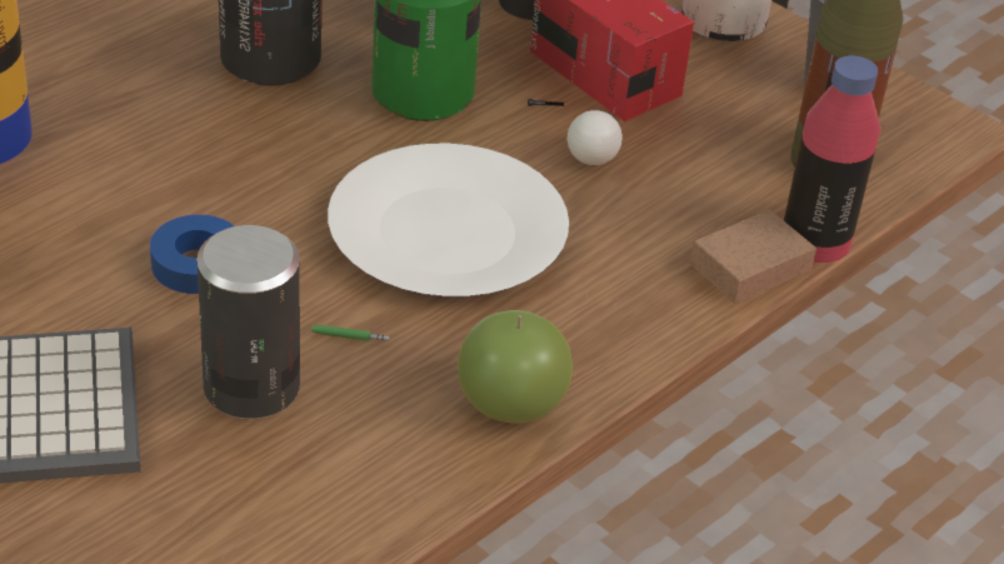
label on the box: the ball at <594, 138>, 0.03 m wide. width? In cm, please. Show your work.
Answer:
True span = 3.0 cm (as stated)
There's nothing to calculate: the width is 3.0 cm.
